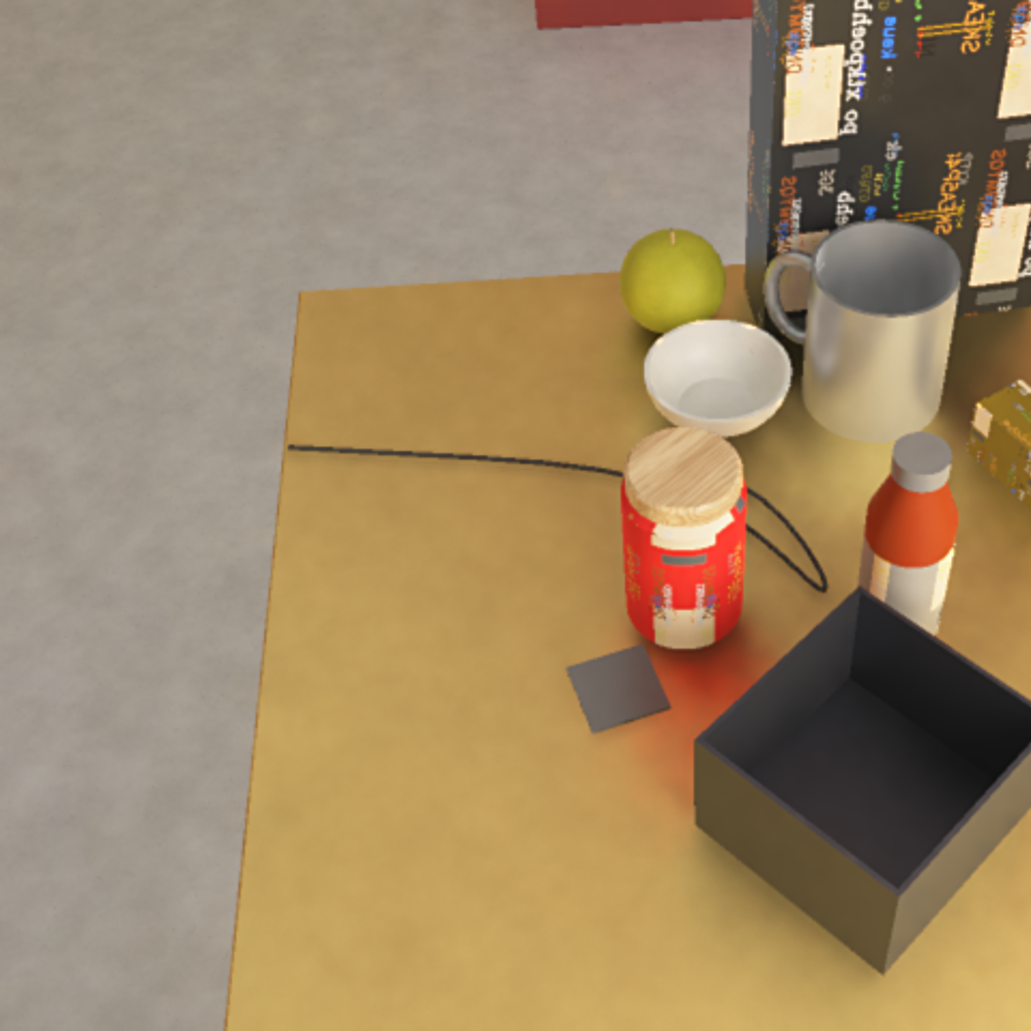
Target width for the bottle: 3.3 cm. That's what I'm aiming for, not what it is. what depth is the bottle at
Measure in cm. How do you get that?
True span ≈ 4.7 cm
Edge pixels: (867, 521), (955, 538)
Span in the image = √((955 − 867)² + (538 − 521)²) = 90 px
Focal length ≈ 1600 px
Distance = focal length × true span / span in the image = 1600 × 4.7 / 90 = 83.6 cm
